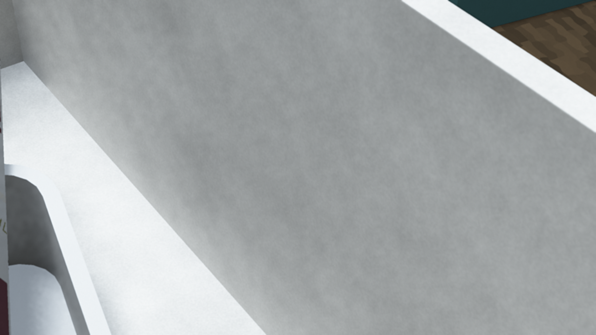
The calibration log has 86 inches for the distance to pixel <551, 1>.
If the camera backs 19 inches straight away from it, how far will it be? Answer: 105 inches
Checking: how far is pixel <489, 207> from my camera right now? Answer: 11 inches
